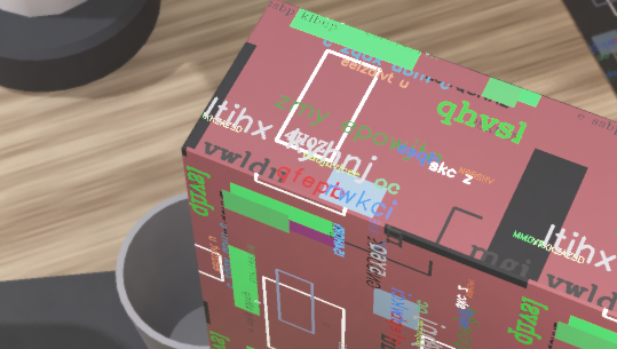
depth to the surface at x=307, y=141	0.454m
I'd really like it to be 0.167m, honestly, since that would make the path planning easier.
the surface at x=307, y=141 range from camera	0.454m
